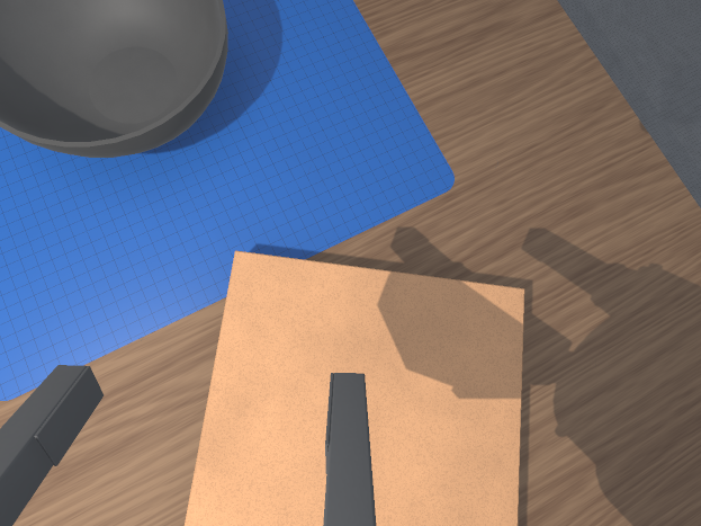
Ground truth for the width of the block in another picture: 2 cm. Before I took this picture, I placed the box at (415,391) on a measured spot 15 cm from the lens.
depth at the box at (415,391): 15 cm
